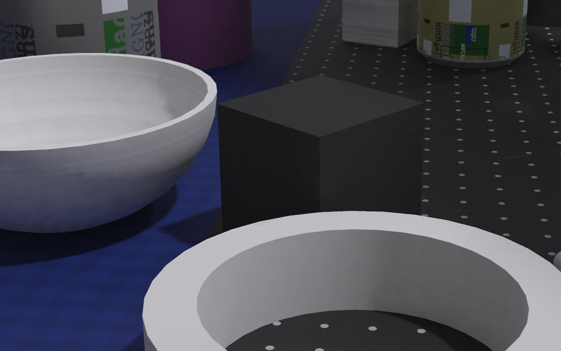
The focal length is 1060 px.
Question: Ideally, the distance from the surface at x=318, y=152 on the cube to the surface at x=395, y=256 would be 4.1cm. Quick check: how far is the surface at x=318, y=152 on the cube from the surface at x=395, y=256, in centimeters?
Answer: Around 3.6cm, point to point.

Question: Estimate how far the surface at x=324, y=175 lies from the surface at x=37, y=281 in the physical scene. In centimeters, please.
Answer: About 9cm, straight-line.

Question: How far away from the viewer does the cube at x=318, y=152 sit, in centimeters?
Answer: Depth: 29.2cm.

